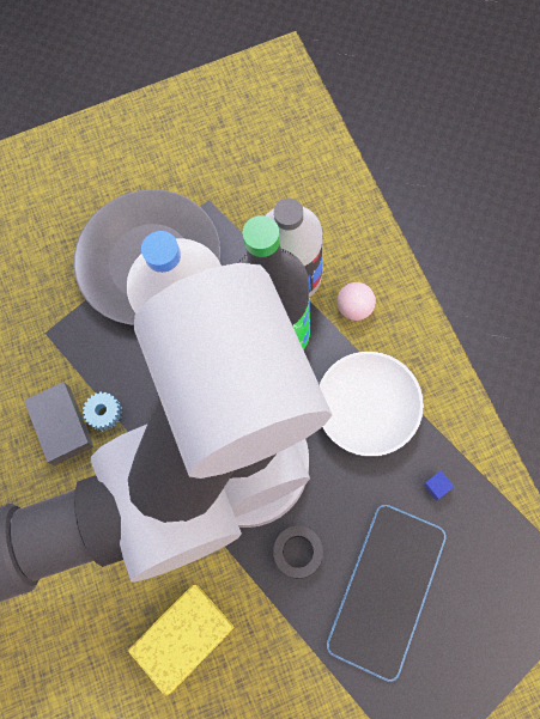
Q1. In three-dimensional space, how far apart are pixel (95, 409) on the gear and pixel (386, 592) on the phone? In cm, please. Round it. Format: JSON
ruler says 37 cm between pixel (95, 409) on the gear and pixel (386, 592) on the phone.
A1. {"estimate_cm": 37}

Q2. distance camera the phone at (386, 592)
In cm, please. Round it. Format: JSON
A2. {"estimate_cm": 87}

